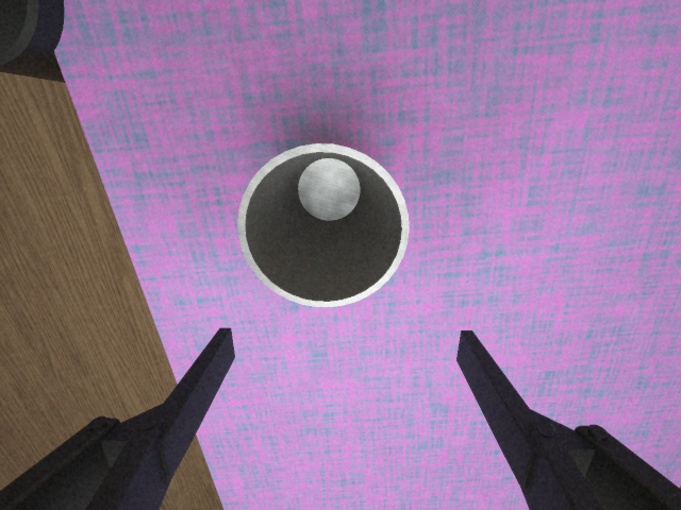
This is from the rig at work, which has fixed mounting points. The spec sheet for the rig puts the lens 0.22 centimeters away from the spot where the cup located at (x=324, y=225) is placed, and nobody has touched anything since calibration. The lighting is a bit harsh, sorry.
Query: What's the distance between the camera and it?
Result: 0.22 centimeters can't be right. It looks like about 21.8 centimeters.
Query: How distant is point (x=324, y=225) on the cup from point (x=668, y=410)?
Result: ~39.1 centimeters
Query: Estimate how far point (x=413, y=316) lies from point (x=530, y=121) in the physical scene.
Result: ~16.5 centimeters
